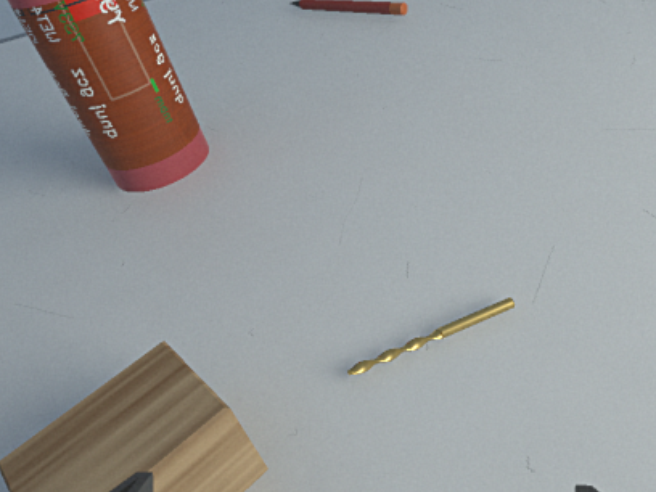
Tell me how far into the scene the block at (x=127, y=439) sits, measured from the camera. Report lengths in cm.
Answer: Approximately 16.5 centimetres.
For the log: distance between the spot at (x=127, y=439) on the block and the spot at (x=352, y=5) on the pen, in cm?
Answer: Approximately 40.5 centimetres.
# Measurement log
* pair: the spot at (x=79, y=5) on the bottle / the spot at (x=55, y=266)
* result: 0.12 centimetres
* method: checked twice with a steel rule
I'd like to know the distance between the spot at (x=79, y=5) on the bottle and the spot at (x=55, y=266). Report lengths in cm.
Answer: That 0.12 centimetres doesn't fit this picture. I'd estimate 12.4 centimetres.
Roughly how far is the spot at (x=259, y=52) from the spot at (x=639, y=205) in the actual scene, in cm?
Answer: Approximately 32.8 centimetres.
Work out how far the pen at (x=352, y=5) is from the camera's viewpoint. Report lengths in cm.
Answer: Approximately 47.9 centimetres.
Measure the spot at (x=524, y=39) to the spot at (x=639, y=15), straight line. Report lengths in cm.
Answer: Approximately 6.9 centimetres.
